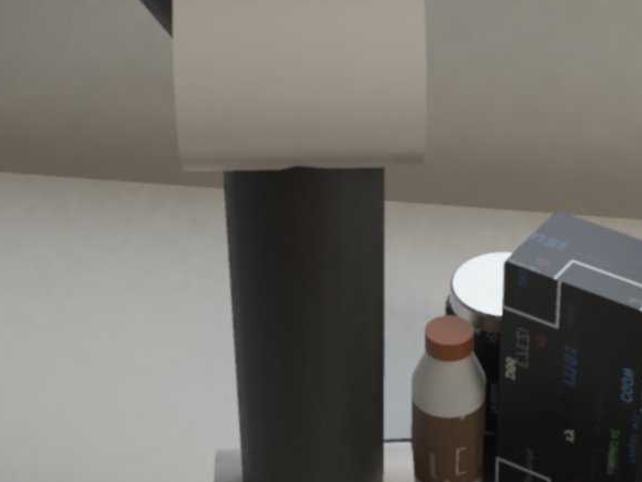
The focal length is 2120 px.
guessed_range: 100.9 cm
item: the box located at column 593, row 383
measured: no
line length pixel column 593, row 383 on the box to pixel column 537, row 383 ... 4.1 cm
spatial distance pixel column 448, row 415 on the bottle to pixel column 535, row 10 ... 40.6 cm
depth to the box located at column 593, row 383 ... 124.4 cm
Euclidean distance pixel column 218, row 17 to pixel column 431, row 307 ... 69.4 cm
